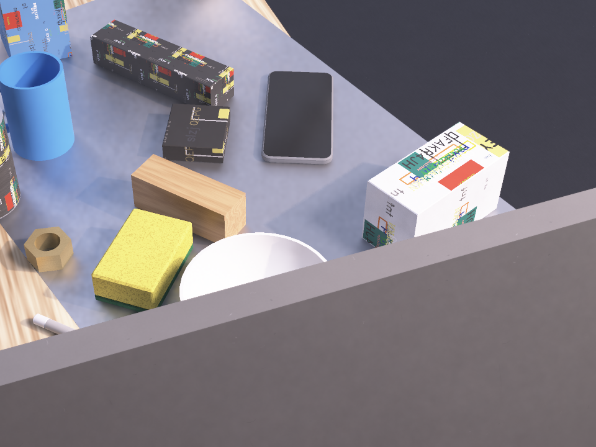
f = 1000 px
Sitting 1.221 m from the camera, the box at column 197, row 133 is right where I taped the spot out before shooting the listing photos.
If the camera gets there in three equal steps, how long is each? That comes to 0.407 m.
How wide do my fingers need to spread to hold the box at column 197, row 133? 0.076 m wide.
